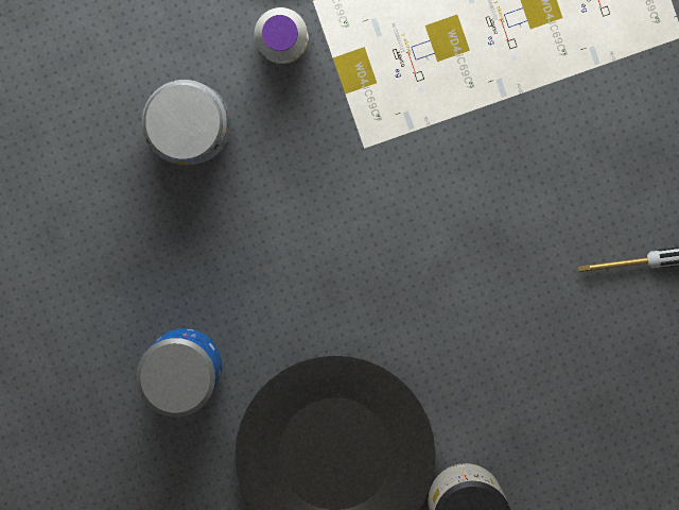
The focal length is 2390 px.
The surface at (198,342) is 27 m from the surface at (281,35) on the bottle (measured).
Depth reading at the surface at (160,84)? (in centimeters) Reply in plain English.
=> I'd say 210cm.
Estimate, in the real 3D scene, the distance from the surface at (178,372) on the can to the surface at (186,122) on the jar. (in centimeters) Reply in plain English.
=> The distance is about 21cm.
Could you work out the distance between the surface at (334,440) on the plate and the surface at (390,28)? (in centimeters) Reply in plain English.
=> 37cm or so.
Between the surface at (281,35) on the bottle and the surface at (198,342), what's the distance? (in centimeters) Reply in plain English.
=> It looks closer to 27cm, so I'd double-check that 27 m.
